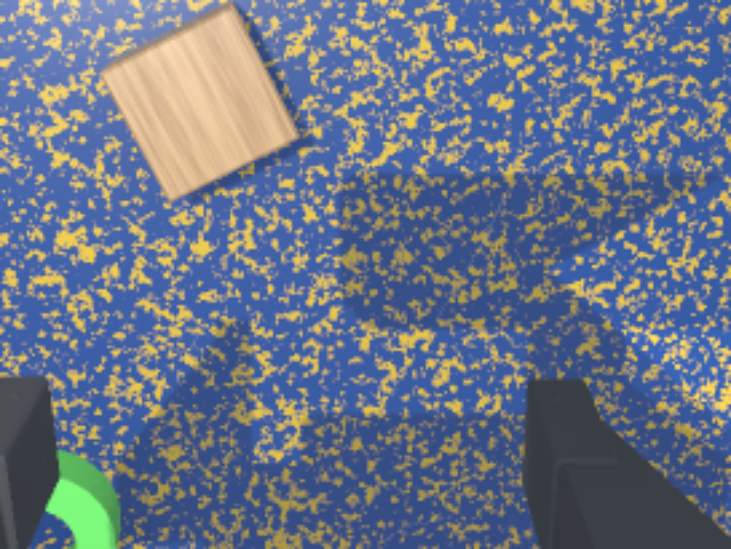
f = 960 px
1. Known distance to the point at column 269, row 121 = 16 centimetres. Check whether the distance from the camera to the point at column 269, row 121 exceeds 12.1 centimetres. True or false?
true
